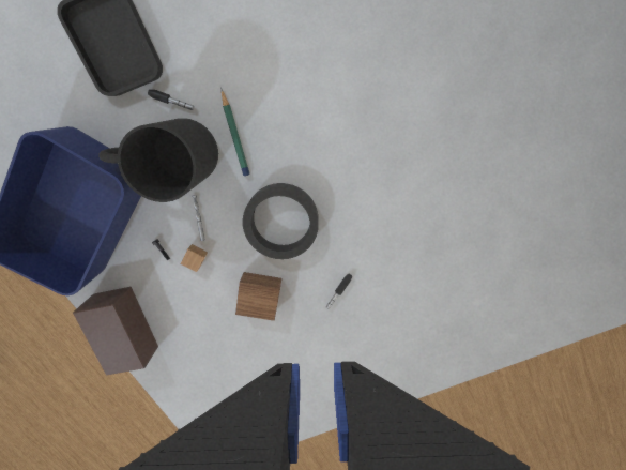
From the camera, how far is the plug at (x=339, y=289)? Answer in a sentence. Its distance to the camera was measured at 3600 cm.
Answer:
That 3600 cm doesn't fit this picture. I'd estimate 53.3 cm.
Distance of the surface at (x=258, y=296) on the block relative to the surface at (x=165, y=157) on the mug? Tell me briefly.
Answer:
Just about 21.5 cm.
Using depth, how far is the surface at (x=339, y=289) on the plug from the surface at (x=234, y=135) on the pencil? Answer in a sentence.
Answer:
That's roughly 25 cm.
